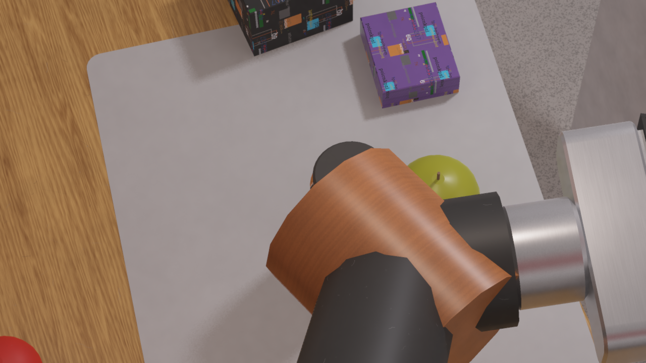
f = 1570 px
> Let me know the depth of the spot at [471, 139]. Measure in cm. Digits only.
140.6
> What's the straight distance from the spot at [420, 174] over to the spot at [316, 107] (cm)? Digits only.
15.5
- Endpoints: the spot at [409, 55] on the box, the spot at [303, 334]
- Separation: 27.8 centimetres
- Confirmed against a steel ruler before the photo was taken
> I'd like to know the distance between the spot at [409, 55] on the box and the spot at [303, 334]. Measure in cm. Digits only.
27.8
